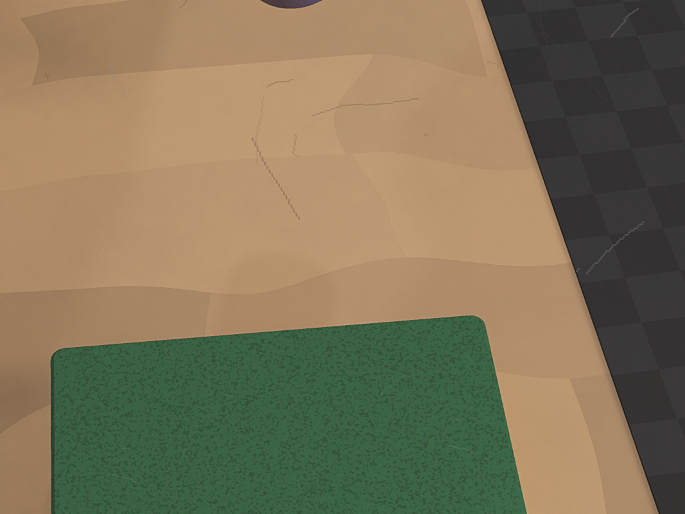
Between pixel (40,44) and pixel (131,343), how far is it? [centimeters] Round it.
About 16 cm
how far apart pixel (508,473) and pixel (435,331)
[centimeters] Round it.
About 5 cm
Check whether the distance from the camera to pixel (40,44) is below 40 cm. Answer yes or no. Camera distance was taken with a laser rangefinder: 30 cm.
Yes
